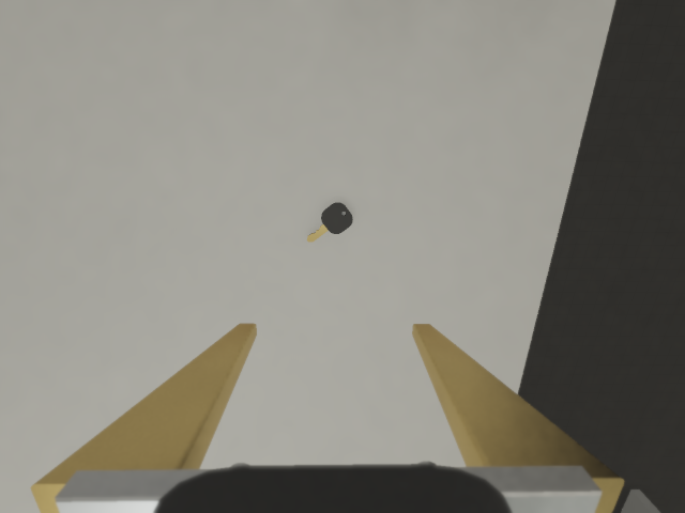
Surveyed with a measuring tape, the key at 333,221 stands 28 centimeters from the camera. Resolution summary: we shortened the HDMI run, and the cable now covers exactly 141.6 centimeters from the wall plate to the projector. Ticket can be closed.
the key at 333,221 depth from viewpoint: 28 centimeters
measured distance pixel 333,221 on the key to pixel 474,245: 13.9 centimeters
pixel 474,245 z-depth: 29.6 centimeters
